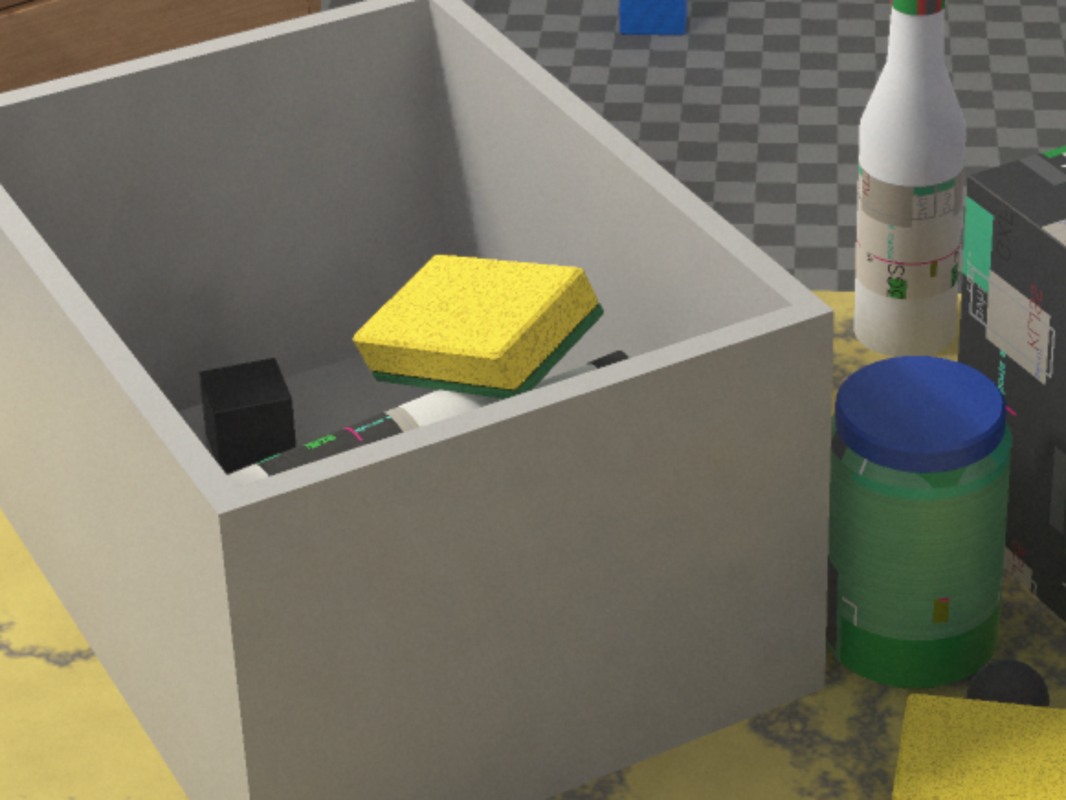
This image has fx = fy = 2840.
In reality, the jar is 8 centimeters wide.
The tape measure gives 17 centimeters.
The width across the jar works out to 17 centimeters.
